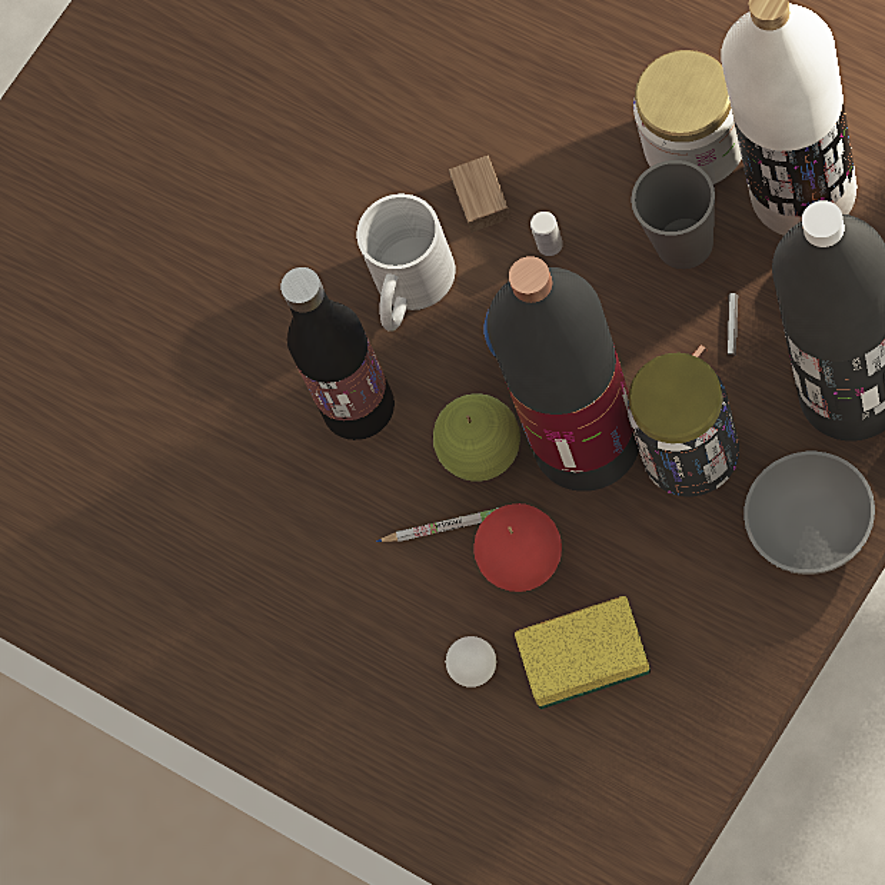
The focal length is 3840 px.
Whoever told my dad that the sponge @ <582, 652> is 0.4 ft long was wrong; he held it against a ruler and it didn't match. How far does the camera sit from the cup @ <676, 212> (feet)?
10.3 ft.

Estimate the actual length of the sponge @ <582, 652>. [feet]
0.3 ft.

